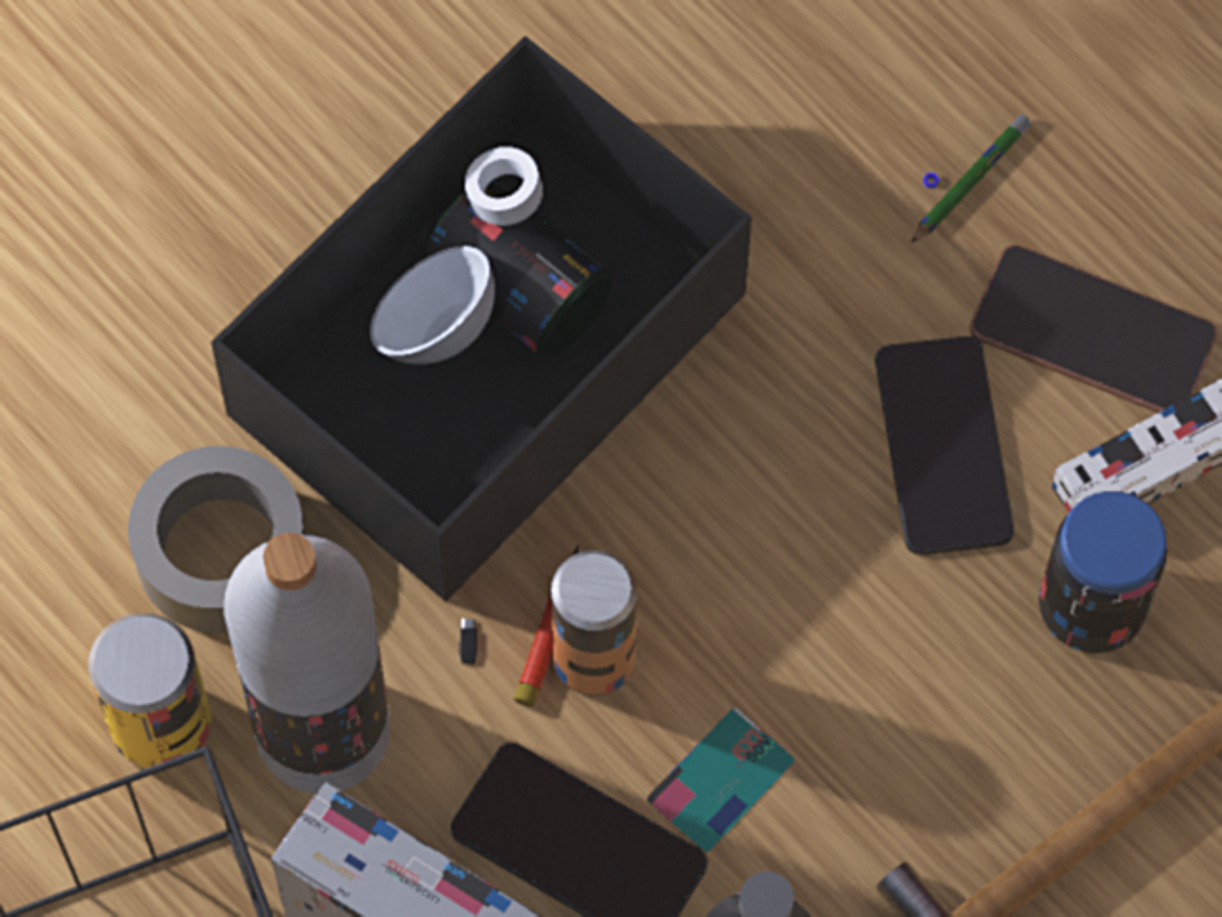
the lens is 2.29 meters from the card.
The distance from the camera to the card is 2.29 meters.
